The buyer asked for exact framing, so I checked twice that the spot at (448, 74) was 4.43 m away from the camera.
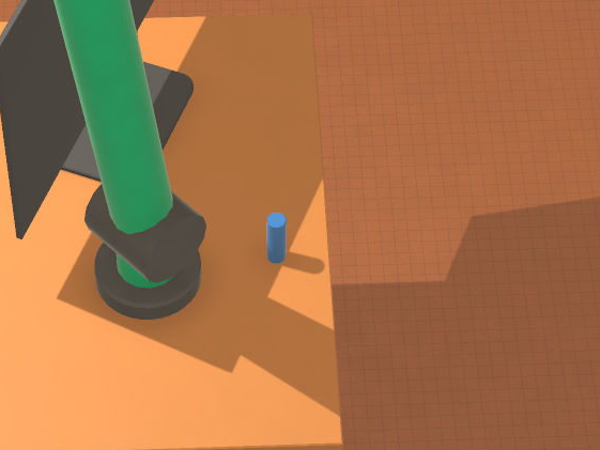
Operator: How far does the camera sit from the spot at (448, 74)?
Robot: 4.43 m.
